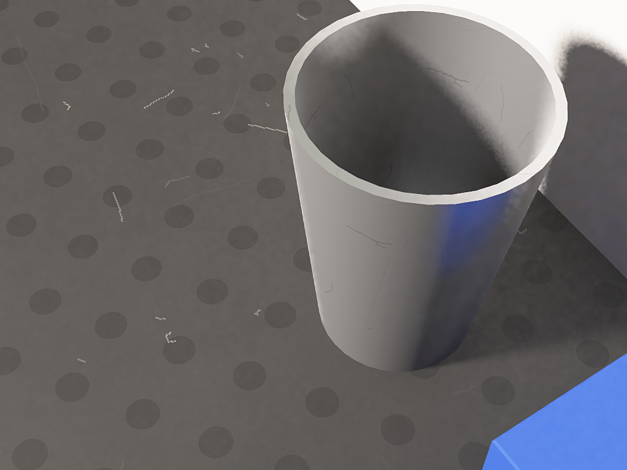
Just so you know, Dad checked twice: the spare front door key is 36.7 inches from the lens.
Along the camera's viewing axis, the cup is 12.3 inches out.
